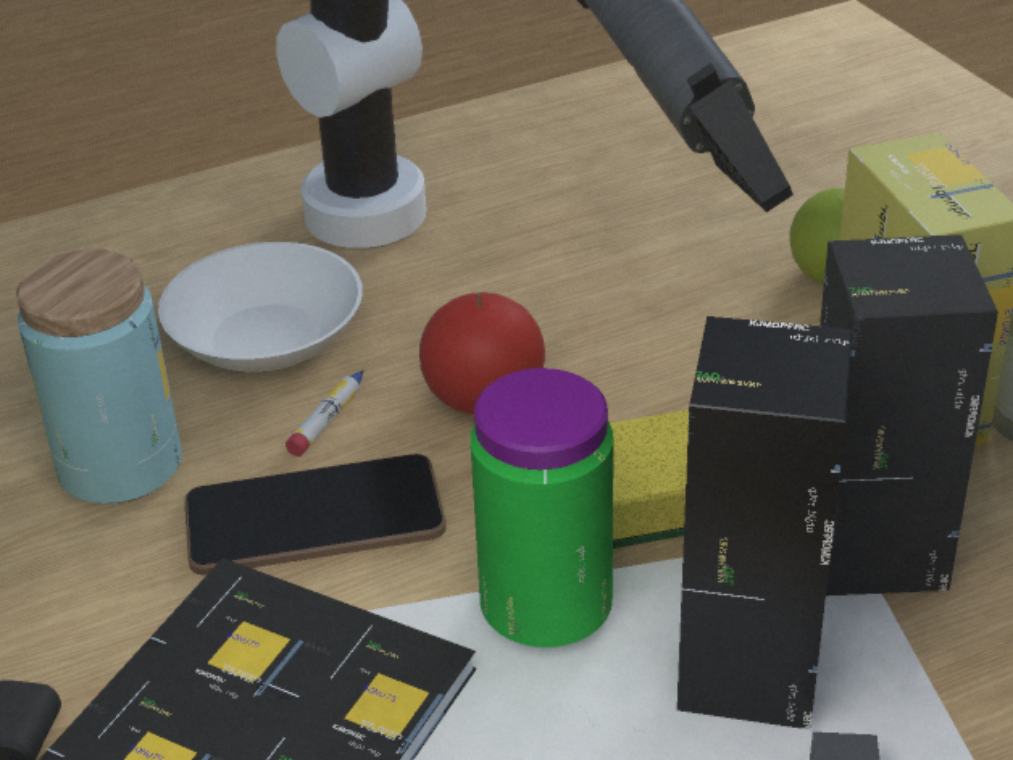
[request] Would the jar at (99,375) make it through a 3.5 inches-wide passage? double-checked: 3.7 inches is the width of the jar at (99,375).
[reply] no
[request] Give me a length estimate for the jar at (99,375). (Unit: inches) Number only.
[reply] 7.6
